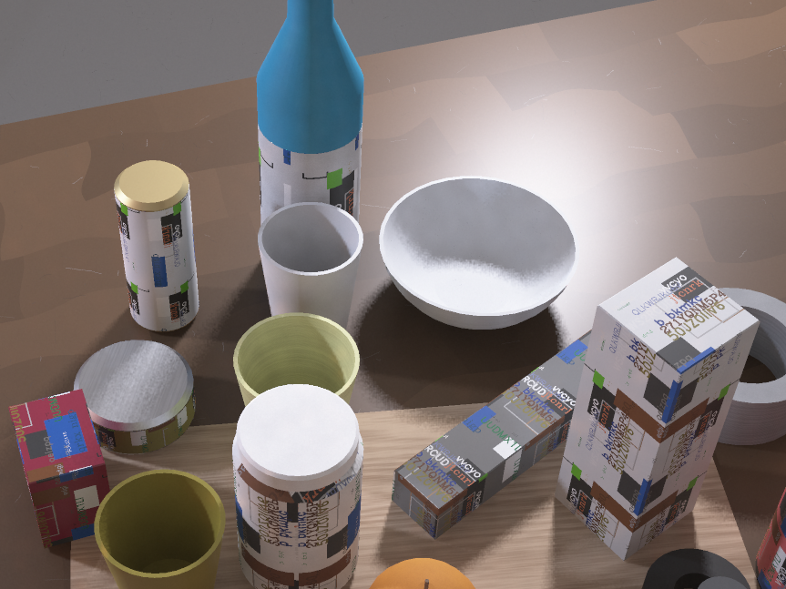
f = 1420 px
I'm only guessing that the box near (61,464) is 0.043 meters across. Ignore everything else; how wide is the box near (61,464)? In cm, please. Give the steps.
Depth ≈ 90.7 cm
Endpoints: (26, 477), (103, 458)
Size in the image = √((103 - 26)² + (477 - 458)²) = 79 px
True size = depth × size in the image / focal length = 90.7 × 79 / 1420 = 5.0 cm
